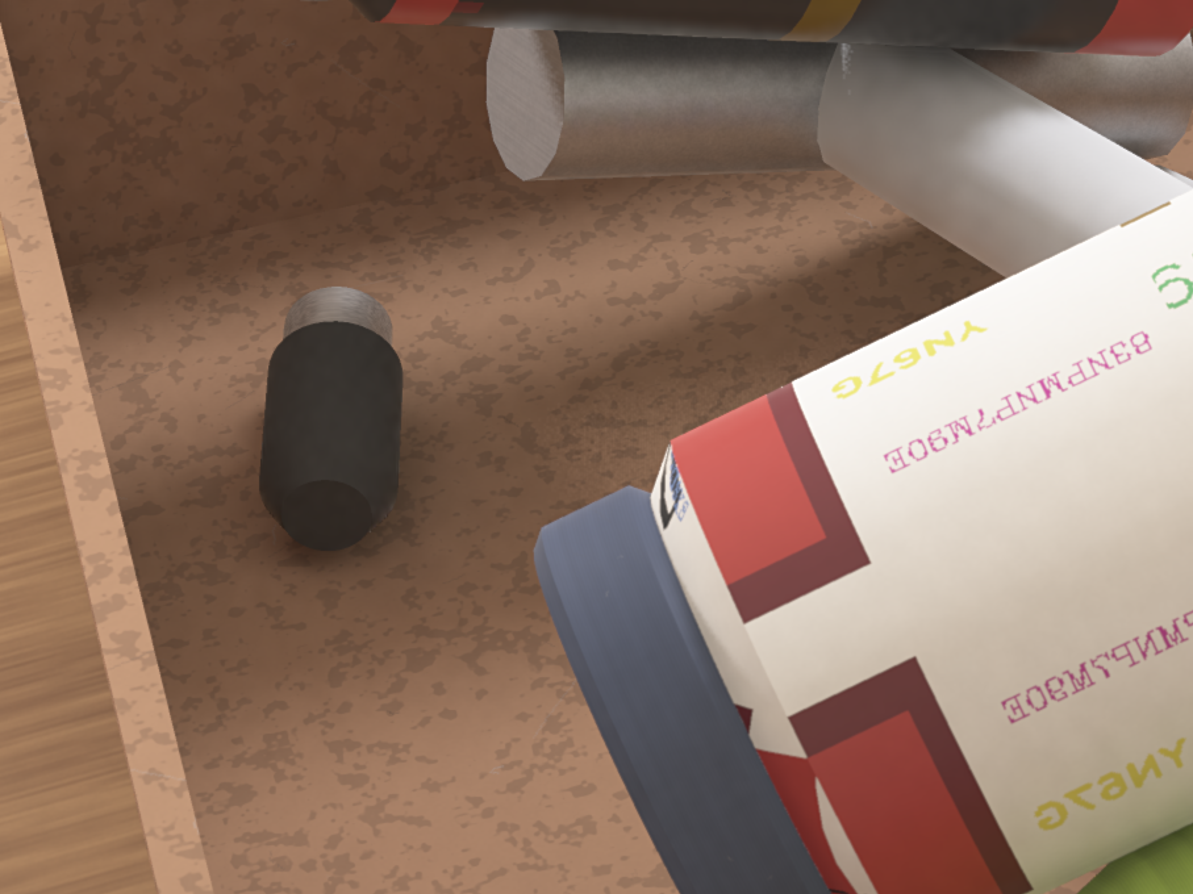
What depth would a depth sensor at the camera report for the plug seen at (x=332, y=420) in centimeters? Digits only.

76.3

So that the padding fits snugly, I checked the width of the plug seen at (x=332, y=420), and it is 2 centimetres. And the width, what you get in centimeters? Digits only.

2

